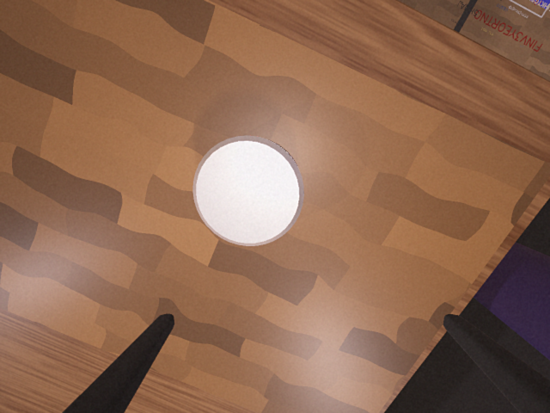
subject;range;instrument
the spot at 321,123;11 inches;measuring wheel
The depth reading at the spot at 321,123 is 11 inches.
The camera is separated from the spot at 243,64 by 11 inches.
